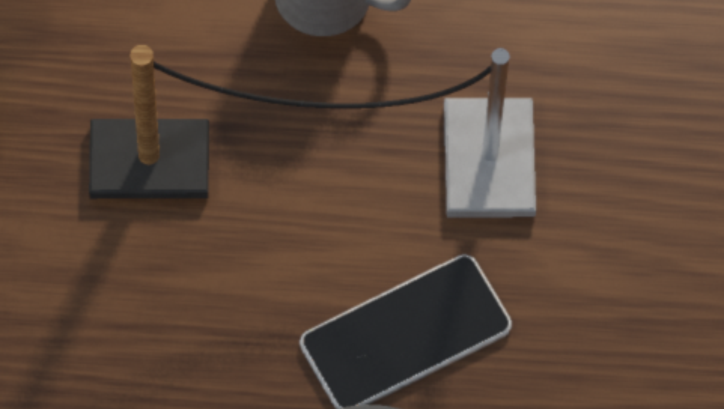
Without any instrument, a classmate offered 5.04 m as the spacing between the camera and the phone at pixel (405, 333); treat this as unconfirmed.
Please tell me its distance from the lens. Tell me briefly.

3.22 m, roughly.

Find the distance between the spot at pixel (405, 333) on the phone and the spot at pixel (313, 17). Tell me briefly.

I get 0.27 m.

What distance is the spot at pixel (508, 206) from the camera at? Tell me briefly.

Estimated at 3.26 m.

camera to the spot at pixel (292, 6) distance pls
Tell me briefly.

About 3.3 m.

